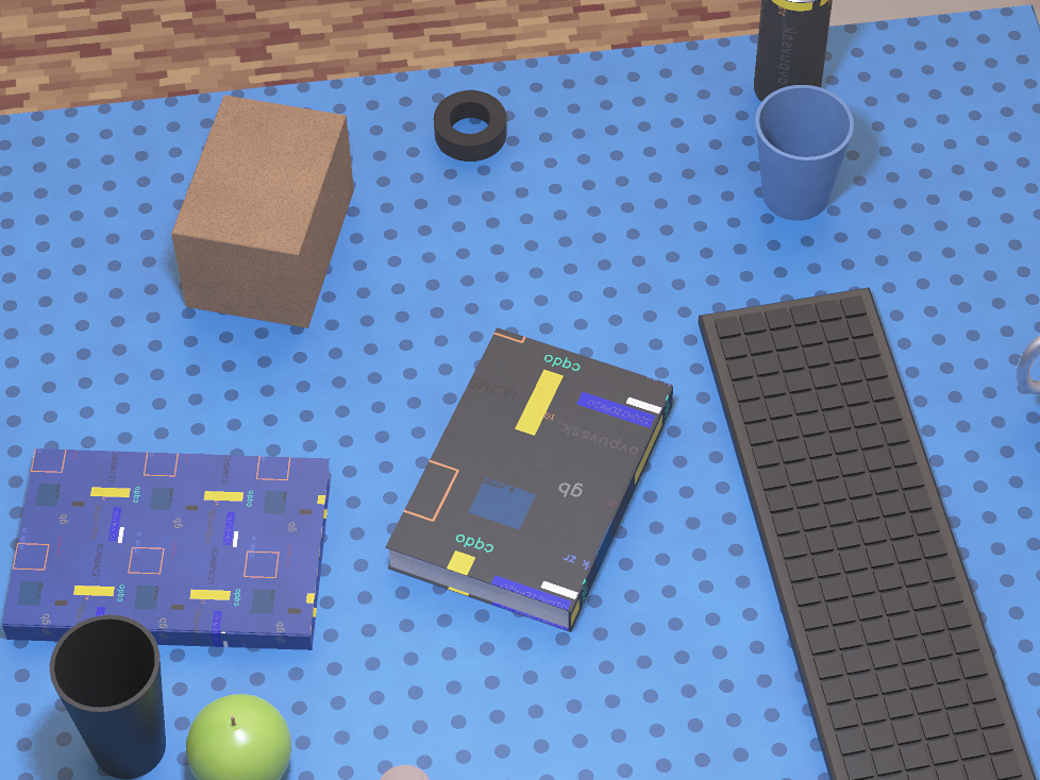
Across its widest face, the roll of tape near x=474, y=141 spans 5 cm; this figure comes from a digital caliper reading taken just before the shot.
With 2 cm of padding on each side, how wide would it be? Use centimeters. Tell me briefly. It works out to 9 cm.
